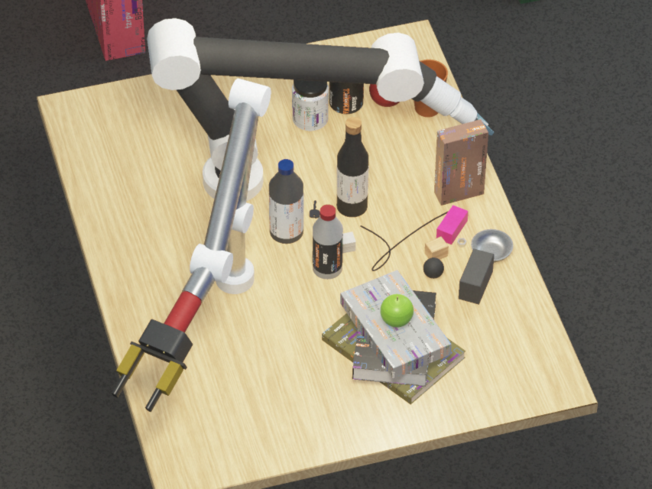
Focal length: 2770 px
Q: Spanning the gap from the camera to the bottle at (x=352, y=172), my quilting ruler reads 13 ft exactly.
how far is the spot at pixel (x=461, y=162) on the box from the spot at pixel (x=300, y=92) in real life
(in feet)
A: 1 ft.
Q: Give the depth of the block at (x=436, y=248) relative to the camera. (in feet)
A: 13 ft.
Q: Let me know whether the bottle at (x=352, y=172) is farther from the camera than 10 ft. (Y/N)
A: Y.
